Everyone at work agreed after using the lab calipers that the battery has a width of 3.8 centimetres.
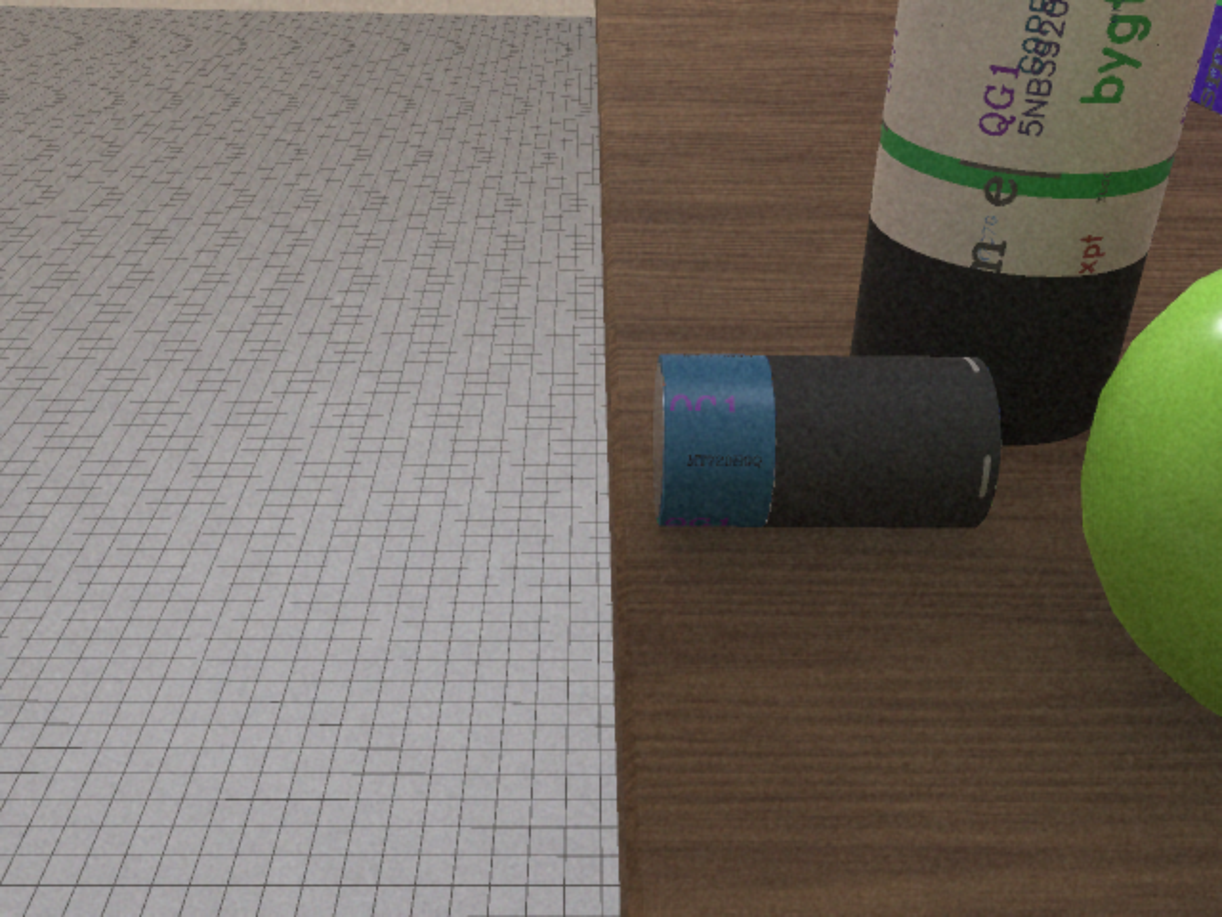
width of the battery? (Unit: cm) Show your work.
Real span ≈ 3.8 cm (your figure)
No estimate is needed, so the answer is 3.8 cm.
